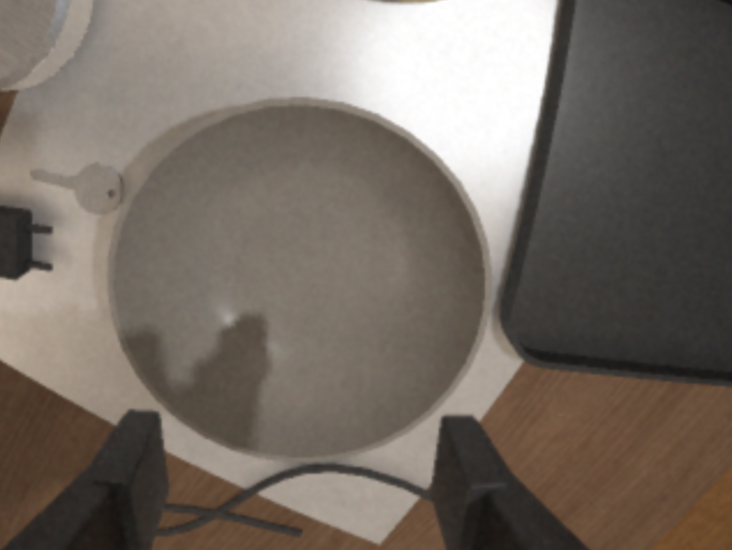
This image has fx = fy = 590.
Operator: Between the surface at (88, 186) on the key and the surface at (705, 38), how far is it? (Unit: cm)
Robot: 31.9 cm
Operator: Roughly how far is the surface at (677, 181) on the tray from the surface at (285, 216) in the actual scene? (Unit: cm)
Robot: 20.1 cm
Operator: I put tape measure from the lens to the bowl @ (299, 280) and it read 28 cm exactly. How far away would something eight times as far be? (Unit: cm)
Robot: 224 cm
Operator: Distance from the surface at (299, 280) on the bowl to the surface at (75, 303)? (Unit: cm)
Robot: 11.9 cm
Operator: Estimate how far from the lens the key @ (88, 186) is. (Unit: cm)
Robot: 25.9 cm
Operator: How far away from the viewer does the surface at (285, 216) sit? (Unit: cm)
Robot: 27 cm
